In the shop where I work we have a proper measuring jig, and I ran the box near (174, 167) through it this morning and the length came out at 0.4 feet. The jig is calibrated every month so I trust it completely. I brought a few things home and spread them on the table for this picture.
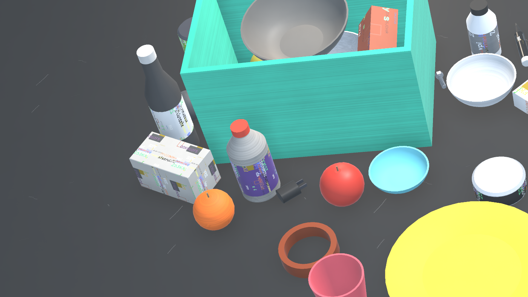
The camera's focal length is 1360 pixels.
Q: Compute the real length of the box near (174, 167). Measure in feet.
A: Along its longest axis, the box near (174, 167) measures 0.4 feet.
